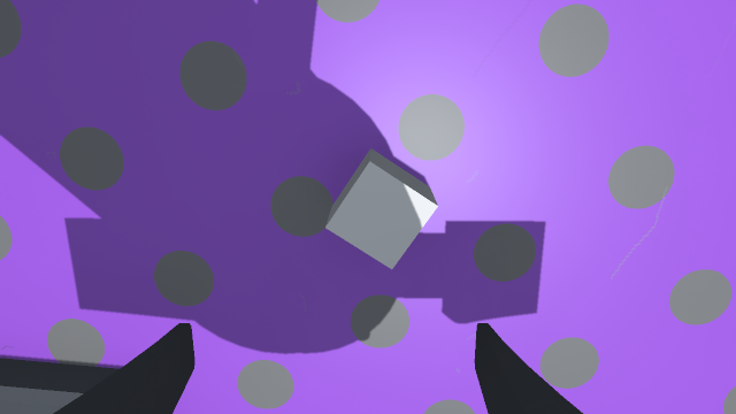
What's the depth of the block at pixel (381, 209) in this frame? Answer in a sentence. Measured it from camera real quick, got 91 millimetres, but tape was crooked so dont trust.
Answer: The z-distance from the camera to the block at pixel (381, 209) is 134 millimetres.
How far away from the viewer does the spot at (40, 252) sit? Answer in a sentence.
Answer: In camera coordinates, the spot at (40, 252) has a depth of 163 millimetres.
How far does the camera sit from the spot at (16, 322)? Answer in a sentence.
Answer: The spot at (16, 322) sits 169 millimetres from the camera.
